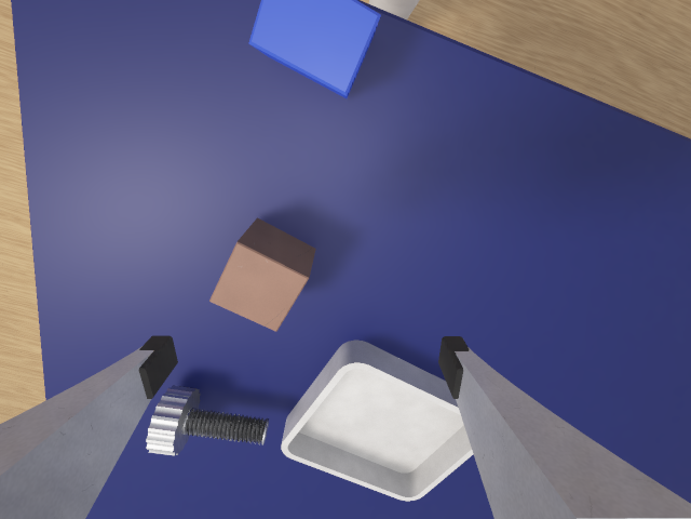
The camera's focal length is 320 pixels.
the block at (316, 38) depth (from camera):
13.4 cm.
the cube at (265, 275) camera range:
17.7 cm.
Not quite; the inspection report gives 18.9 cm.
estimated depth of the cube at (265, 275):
18.9 cm.
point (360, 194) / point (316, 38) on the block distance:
9.3 cm.
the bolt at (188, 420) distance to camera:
26.6 cm.
